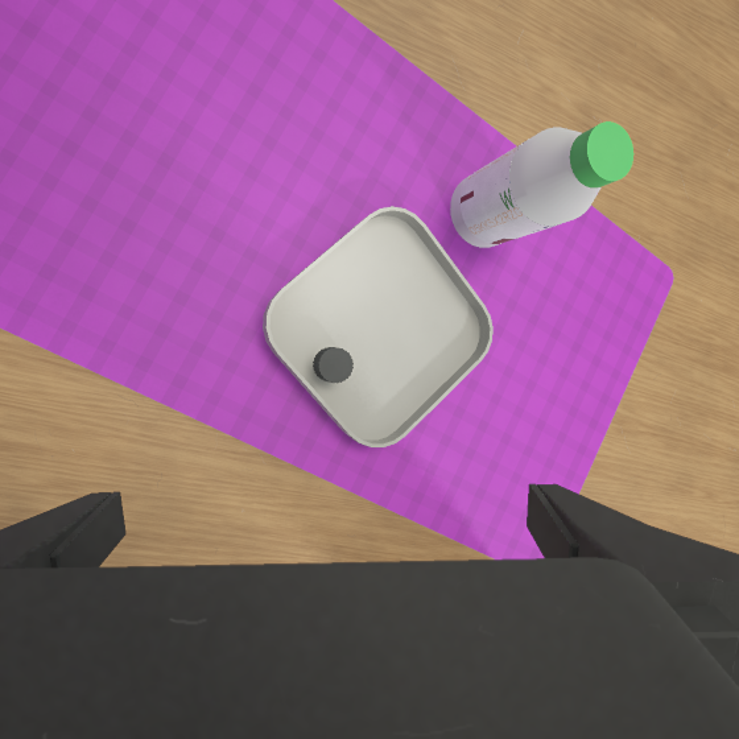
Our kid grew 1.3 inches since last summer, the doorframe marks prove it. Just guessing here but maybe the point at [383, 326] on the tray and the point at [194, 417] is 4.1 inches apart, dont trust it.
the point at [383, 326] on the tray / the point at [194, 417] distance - 5.4 inches.
